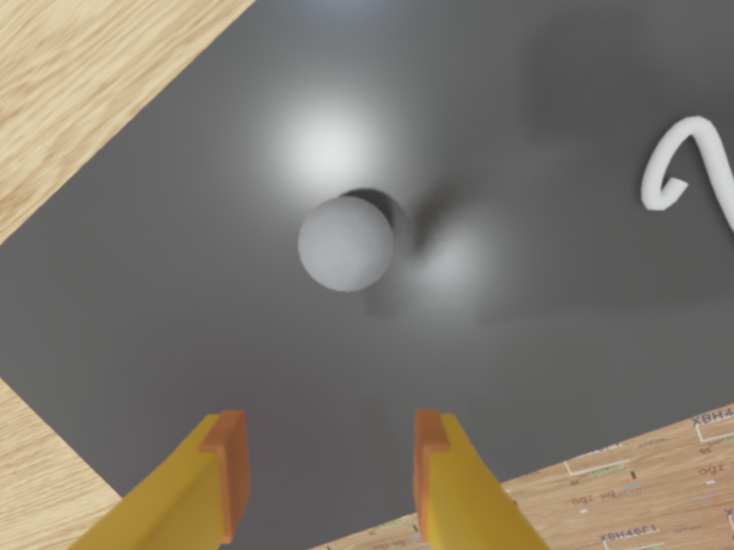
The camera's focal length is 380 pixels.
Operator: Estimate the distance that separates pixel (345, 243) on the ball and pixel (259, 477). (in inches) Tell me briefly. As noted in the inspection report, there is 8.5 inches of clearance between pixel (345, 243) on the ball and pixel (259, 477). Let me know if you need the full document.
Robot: According to the information above, 8.5 inches.
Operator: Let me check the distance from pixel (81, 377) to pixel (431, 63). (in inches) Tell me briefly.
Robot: It comes to 12.1 inches.
